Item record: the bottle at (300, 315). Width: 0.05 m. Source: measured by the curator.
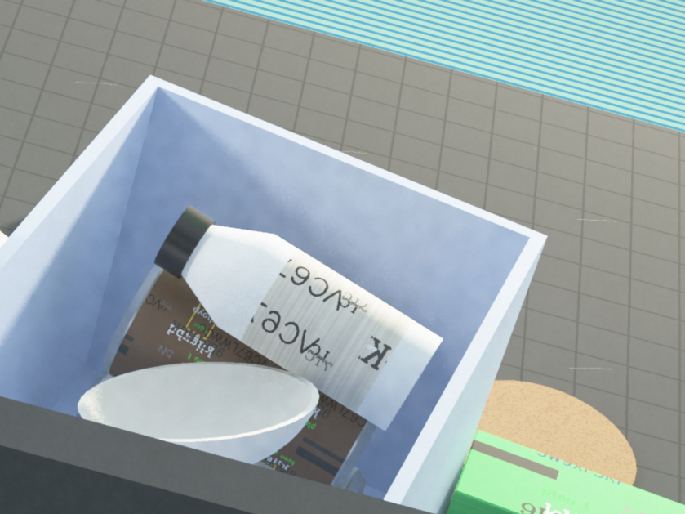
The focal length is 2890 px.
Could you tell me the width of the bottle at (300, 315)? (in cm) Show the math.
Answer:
Physical span = 5.0 cm (your figure)
So the width is 5.0 cm.
